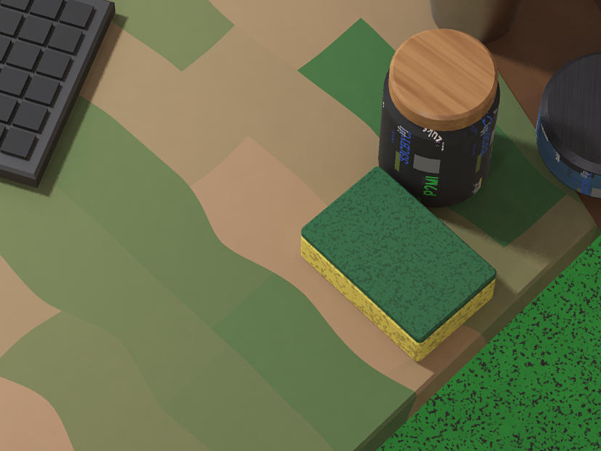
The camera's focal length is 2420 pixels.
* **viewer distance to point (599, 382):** 2.32m.
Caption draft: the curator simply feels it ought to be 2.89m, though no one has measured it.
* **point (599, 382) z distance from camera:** 2.32m.
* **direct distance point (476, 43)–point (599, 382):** 1.03m.
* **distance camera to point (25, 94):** 1.42m.
